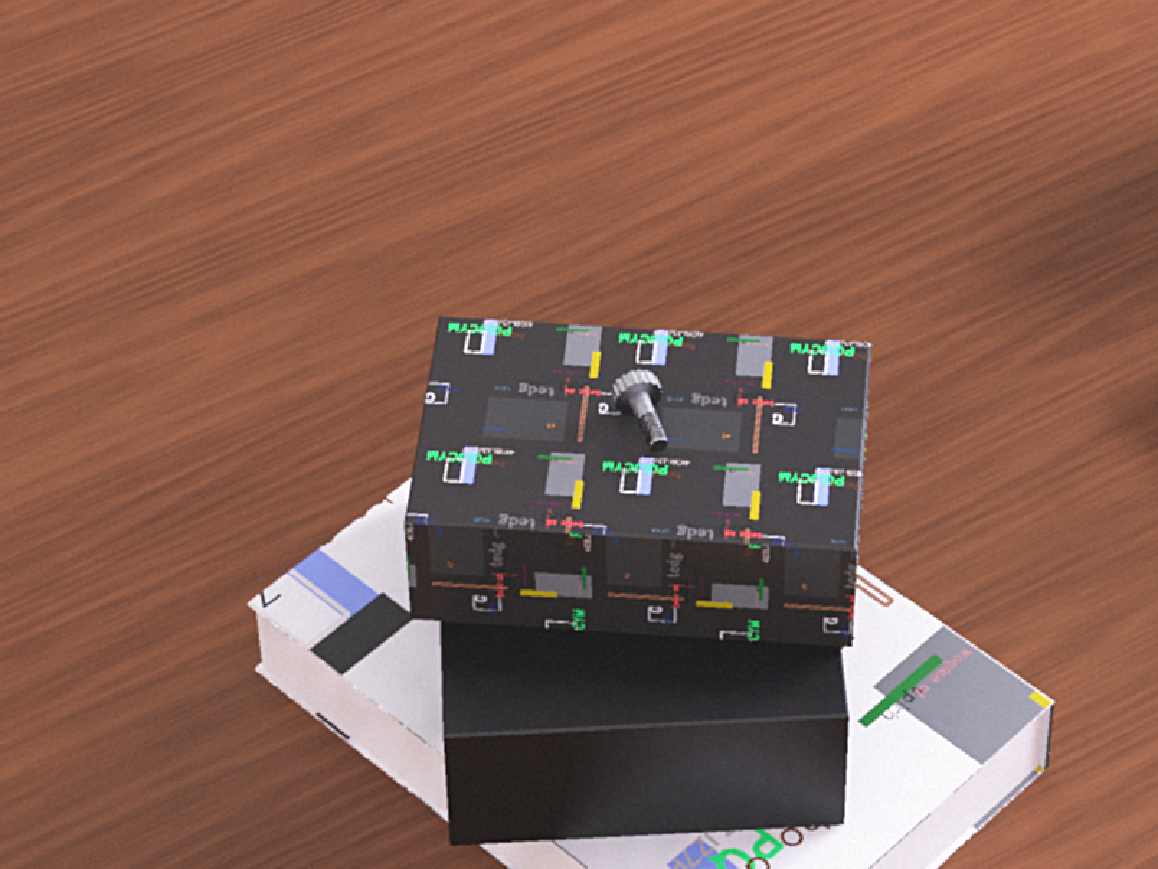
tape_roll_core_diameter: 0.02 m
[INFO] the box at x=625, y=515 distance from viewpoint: 1.22 m
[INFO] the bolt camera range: 1.24 m
